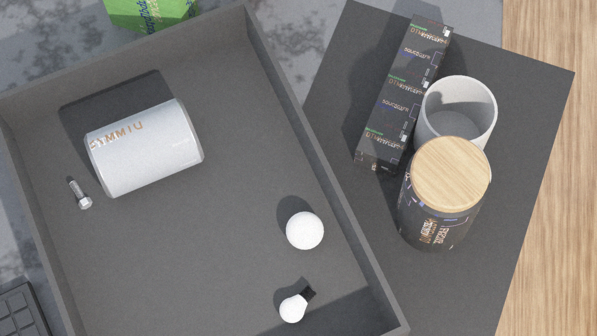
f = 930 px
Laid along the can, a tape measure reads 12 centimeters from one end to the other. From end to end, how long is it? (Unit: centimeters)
12 centimeters

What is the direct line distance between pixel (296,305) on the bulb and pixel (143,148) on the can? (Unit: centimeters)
Roughly 24.7 centimeters

